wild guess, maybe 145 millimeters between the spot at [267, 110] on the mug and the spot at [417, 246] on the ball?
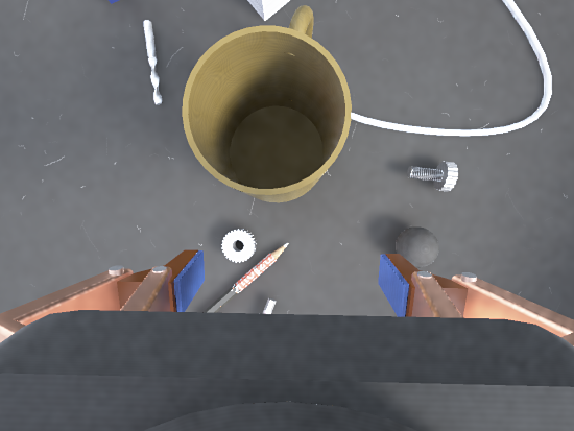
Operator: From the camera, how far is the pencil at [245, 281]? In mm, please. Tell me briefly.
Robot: 256 millimeters or so.
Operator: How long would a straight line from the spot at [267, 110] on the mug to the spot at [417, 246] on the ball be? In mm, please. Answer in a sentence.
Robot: That's roughly 163 millimeters.
